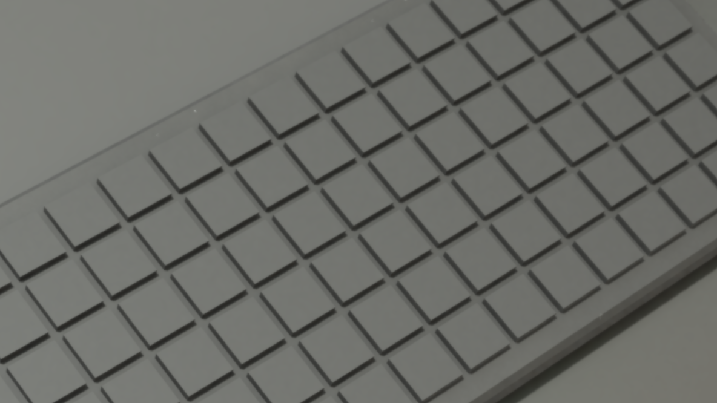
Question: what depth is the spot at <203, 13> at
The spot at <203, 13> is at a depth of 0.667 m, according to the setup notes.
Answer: 0.667 m

